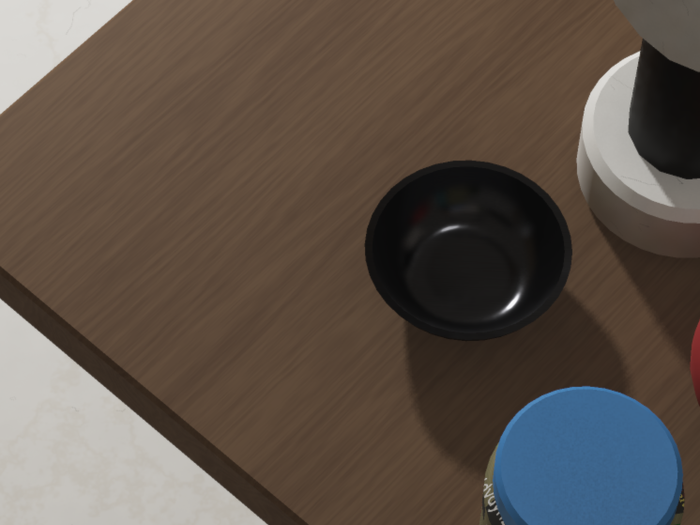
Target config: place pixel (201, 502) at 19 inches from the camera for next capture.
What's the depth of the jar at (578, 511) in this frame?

That's 32 inches.

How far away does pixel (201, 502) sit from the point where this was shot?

Pixel (201, 502) sits about 65 inches away.

